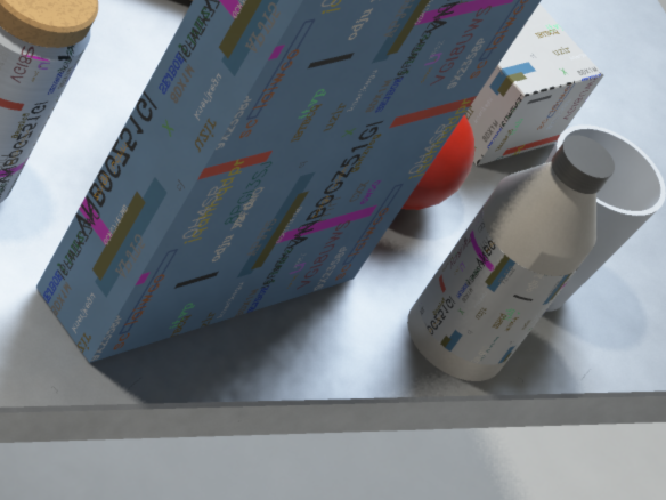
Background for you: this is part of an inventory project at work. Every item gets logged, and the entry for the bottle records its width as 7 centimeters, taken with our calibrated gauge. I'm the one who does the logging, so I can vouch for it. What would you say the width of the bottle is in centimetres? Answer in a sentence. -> The bottle has a width of 7 centimeters.
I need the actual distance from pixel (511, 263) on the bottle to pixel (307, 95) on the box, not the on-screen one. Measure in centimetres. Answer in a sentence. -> Measured point to point, pixel (511, 263) on the bottle and pixel (307, 95) on the box are 24 centimeters apart.
